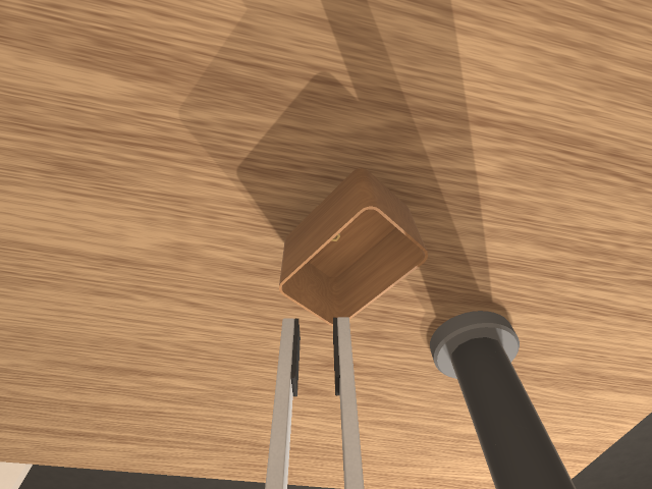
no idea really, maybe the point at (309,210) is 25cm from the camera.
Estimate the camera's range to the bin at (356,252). Roughly 34.2cm.
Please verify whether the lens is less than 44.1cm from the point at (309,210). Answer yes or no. Yes.
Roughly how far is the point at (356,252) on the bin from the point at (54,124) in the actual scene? Roughly 25.4cm.
